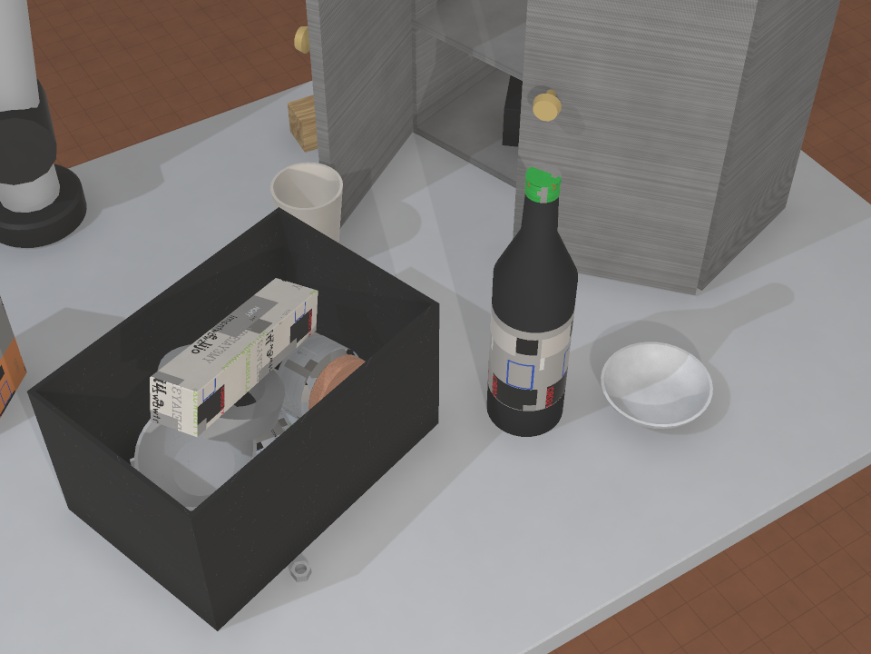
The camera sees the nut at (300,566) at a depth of 116.4 centimeters.
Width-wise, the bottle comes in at 7.3 centimeters.
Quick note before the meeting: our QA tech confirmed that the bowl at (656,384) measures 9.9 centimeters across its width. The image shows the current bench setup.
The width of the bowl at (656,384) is 9.9 centimeters.
